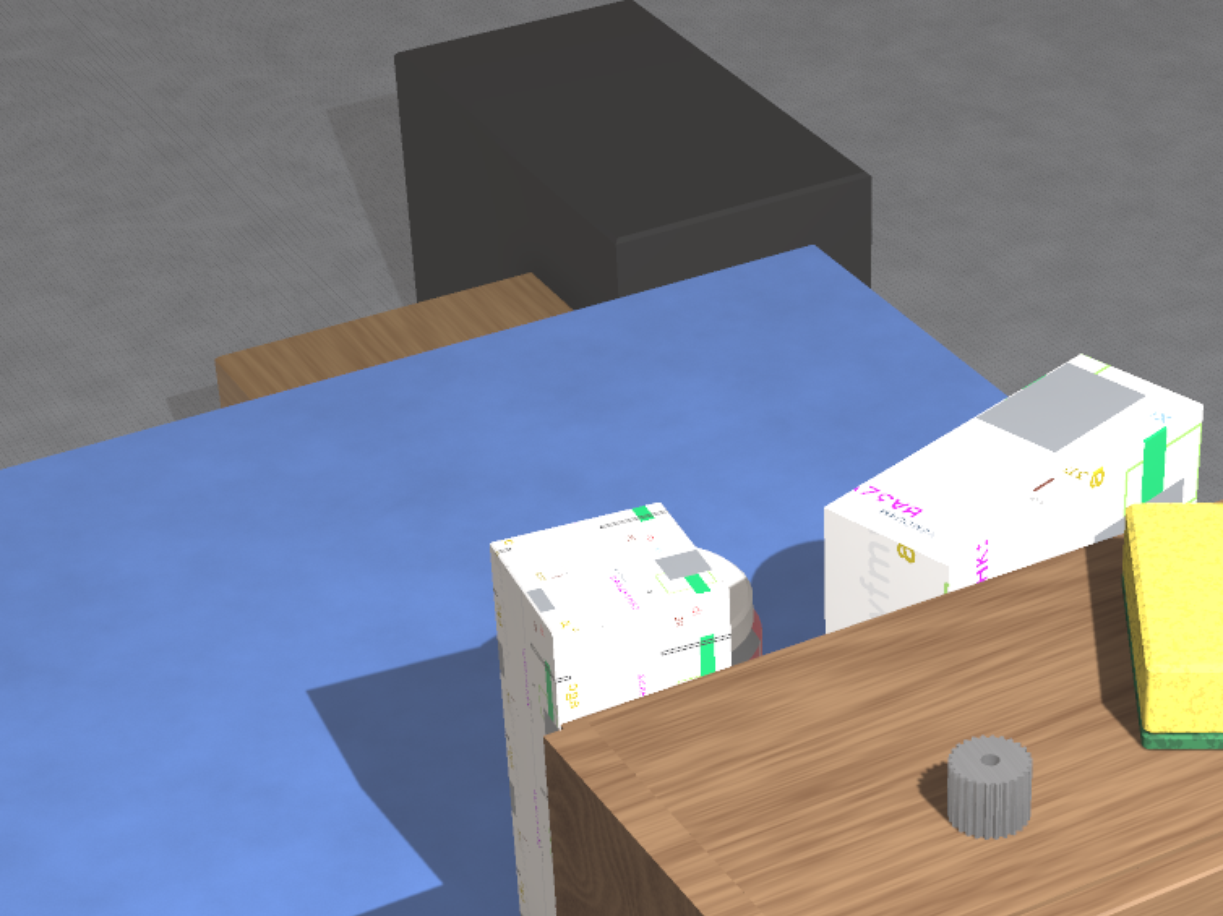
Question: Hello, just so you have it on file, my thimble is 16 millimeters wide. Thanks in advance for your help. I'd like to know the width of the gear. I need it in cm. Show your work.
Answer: Distance from the camera ≈ 98.6 cm
Endpoints: (948, 787), (1030, 787)
Size in the image = 1030 − 948 = 82 px
Focal length ≈ 3200 px
Actual size = distance from the camera × size in the image ÷ focal length = 98.6 × 82 ÷ 3200 = 2.5 cm
